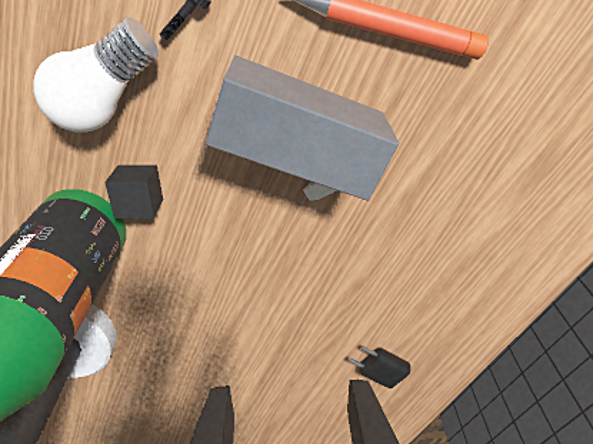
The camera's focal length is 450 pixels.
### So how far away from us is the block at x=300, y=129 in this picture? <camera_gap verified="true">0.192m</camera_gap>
0.192m

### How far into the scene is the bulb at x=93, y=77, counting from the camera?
0.195m

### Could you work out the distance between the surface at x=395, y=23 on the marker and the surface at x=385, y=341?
0.207m

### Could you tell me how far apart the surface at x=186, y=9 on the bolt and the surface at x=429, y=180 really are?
0.148m

